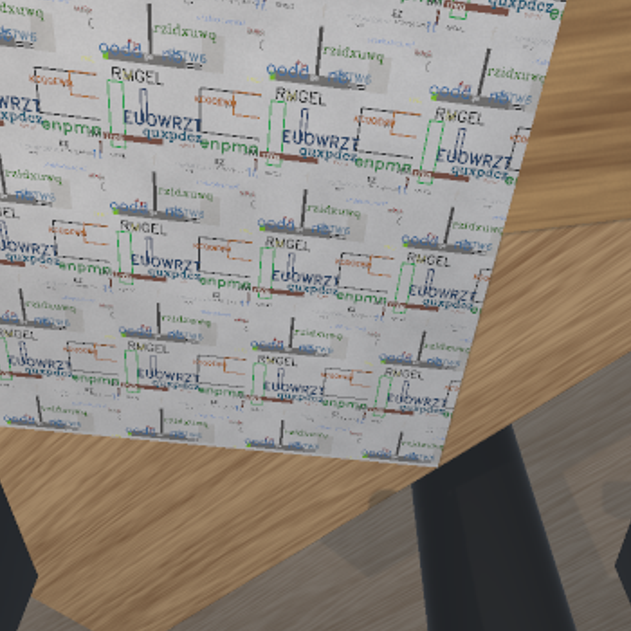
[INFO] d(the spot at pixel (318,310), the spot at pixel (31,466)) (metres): 0.16
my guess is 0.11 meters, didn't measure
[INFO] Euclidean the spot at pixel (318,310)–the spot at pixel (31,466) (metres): 0.16
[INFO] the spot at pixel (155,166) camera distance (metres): 0.25
